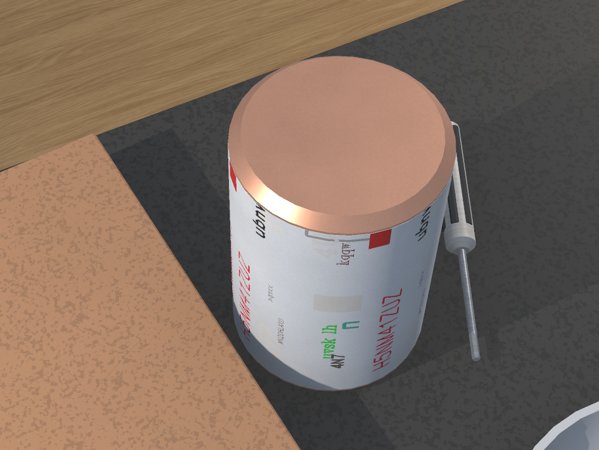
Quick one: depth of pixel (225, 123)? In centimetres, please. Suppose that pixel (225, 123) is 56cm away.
56 centimetres.
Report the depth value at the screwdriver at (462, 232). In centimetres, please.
51.4 centimetres.
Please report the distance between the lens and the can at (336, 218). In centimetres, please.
39.6 centimetres.
